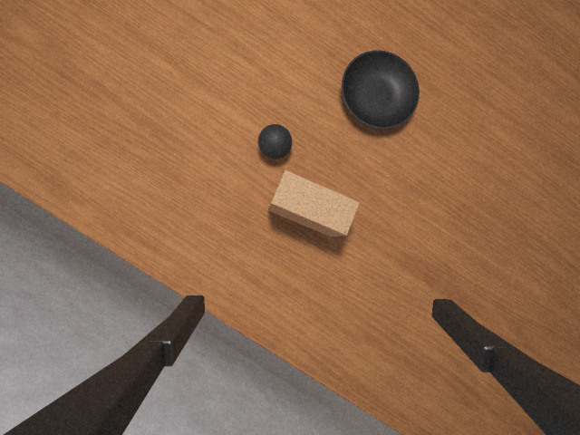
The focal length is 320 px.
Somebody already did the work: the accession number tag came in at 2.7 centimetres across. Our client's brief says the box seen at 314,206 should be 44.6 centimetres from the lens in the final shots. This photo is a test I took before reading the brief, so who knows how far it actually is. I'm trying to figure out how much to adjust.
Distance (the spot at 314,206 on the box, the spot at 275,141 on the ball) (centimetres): 11.8
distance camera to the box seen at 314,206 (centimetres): 42.2
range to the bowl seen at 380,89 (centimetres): 54.2
